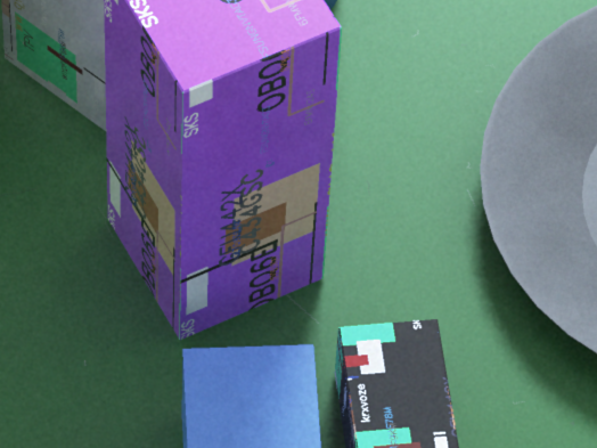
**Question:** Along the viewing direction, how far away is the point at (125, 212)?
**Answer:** 5.3 ft

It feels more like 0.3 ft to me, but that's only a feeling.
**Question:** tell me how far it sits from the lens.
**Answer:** 5.3 ft

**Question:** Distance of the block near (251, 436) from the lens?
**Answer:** 5 ft

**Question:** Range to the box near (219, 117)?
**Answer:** 4.8 ft

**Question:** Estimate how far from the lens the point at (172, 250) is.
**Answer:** 5.1 ft

